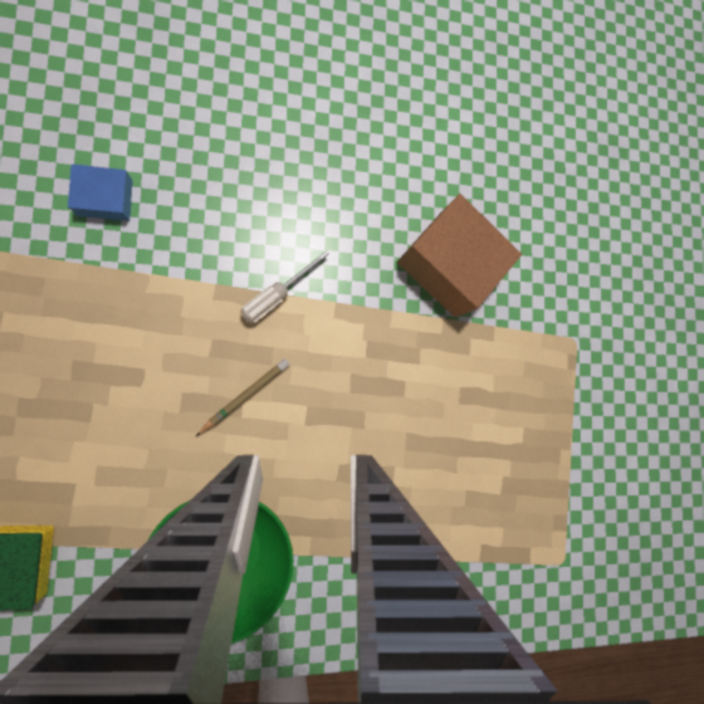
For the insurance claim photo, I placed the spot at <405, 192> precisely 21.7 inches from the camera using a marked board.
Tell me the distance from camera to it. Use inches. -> 21.7 inches
